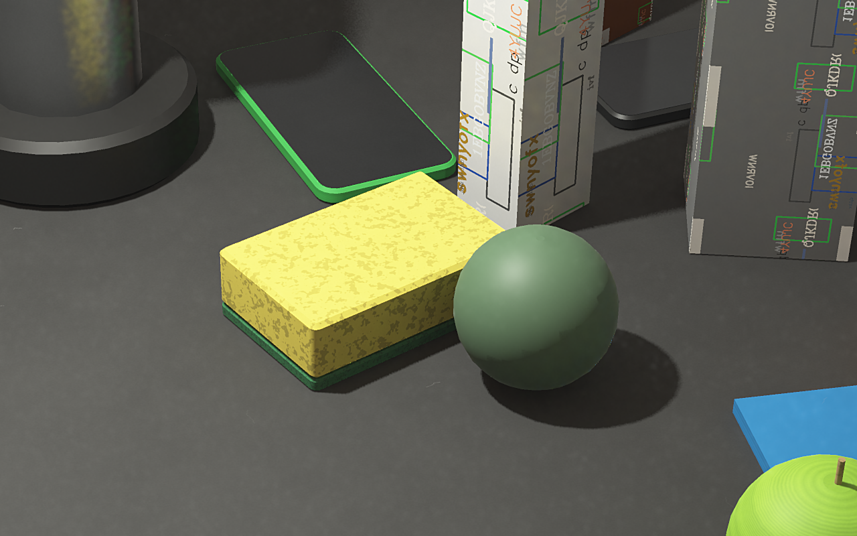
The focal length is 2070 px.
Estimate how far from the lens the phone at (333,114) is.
roughly 100.9 centimeters
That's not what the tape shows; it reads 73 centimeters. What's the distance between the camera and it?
73 centimeters
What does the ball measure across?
roughly 4.7 centimeters
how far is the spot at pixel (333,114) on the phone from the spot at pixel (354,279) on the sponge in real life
roughly 12.9 centimeters
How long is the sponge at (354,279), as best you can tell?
roughly 8.6 centimeters
